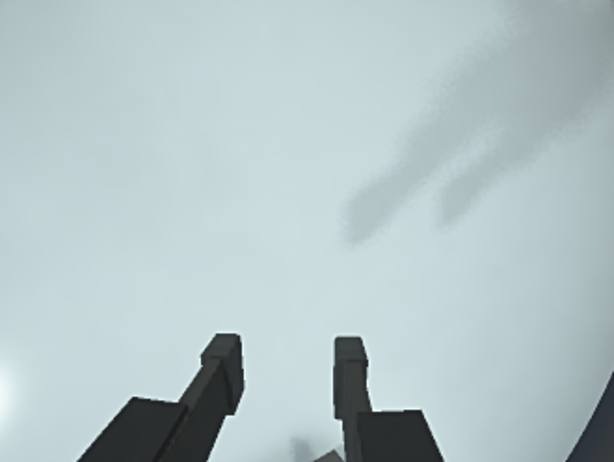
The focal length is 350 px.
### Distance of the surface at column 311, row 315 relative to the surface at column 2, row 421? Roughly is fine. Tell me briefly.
That's roughly 0.22 meters.

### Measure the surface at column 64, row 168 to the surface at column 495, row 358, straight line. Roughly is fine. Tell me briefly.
My estimate is 0.32 meters.

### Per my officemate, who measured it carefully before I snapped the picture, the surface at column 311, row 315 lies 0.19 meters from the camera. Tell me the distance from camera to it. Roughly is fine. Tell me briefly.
That's given as 0.19 meters.

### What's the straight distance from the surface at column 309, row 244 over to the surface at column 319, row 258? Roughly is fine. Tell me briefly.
Straight line: 0.01 meters.

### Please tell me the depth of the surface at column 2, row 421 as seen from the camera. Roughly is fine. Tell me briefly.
0.14 meters.

